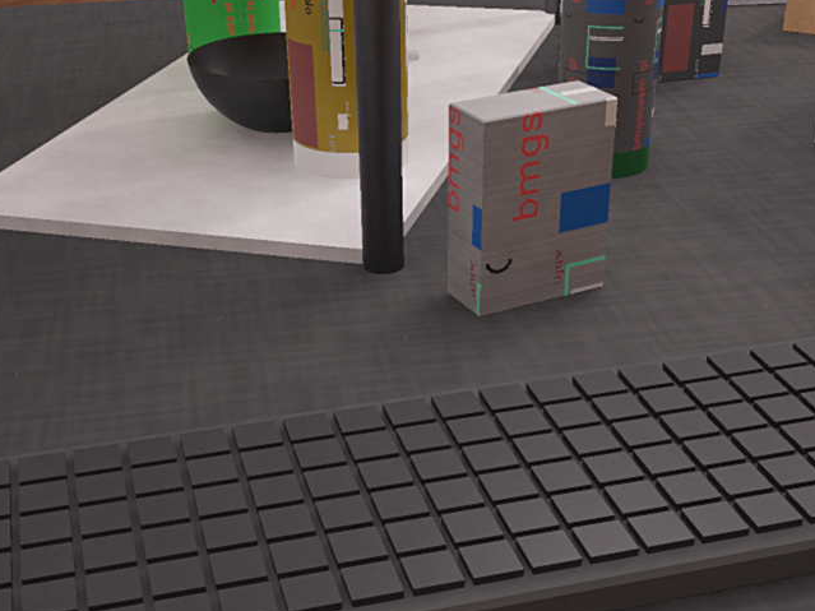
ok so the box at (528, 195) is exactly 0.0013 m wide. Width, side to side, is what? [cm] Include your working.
0.0013 m can't be right, so I'll go by the picture.
Distance ≈ 56.1 cm
Opposite edges: (448, 197), (608, 200)
Span in the image = √((608 − 448)² + (200 − 197)²) = 160 px
Focal length ≈ 1250 px
Actual span = distance × span in the image ÷ focal length = 56.1 × 160 ÷ 1250 = 7.2 cm
